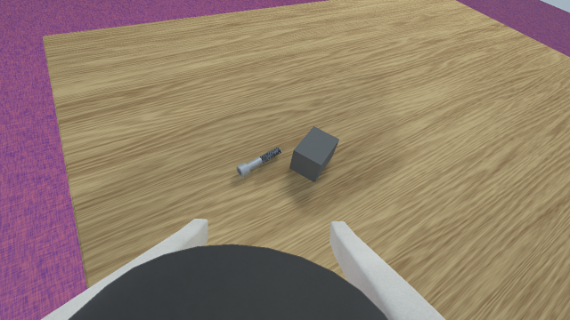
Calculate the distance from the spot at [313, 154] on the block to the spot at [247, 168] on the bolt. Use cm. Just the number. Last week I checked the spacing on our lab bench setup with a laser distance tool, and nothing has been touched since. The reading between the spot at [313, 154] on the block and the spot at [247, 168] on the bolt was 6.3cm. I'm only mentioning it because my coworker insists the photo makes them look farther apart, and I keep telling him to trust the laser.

6.3

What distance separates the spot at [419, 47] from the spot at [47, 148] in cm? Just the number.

132.3

